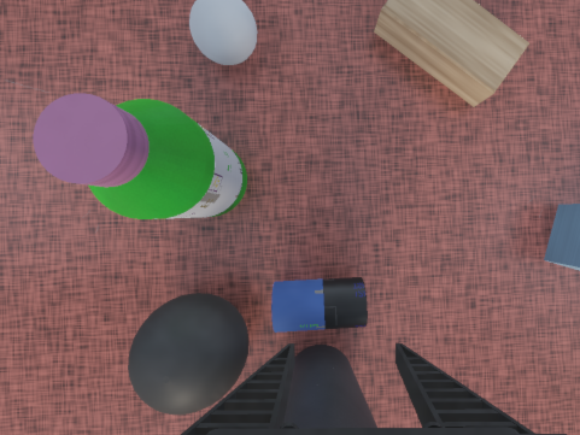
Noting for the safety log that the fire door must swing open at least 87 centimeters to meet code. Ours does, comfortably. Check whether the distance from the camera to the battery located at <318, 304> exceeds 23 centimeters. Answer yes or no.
no

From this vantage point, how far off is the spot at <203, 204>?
roughly 16 centimeters

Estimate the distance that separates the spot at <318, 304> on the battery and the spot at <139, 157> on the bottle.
roughly 13 centimeters

